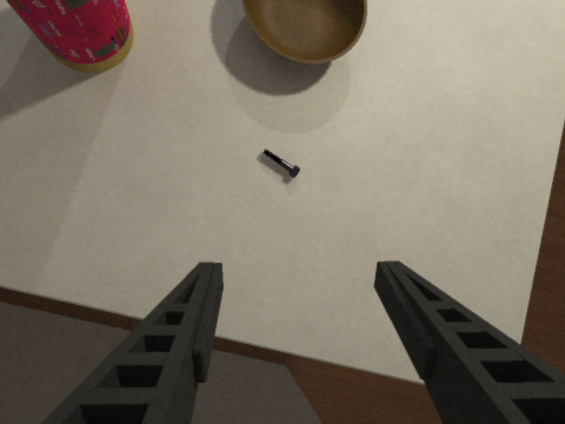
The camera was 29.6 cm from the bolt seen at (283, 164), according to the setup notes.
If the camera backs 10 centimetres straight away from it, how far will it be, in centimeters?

39.6

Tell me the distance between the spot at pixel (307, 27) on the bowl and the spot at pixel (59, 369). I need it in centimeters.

67.7

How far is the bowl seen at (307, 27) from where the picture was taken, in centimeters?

31.1

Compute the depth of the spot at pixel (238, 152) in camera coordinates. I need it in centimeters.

29.5

